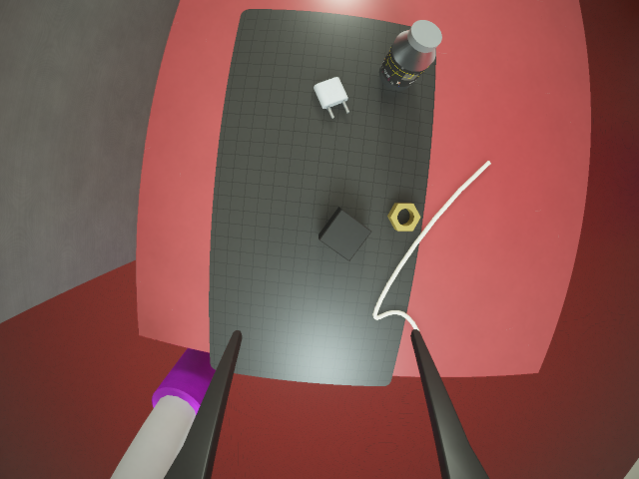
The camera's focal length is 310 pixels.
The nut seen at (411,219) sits 0.359 meters from the camera.
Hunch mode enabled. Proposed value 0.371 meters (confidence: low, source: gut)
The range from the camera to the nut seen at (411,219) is 0.359 meters.
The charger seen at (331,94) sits 0.328 meters from the camera.
